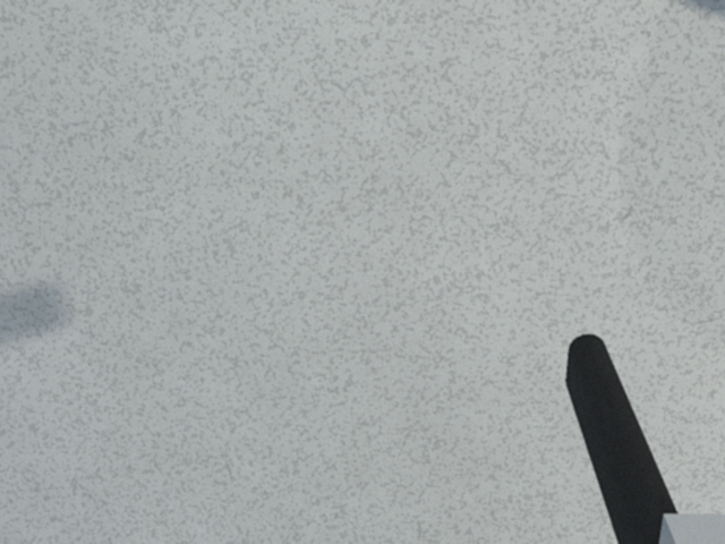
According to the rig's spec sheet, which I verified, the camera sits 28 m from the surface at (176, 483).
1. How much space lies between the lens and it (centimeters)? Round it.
That 28 m doesn't fit this picture. I'd estimate 28 centimetres.
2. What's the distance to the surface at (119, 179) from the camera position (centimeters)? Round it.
~25 centimetres
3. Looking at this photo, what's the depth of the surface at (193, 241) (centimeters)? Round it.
~25 centimetres
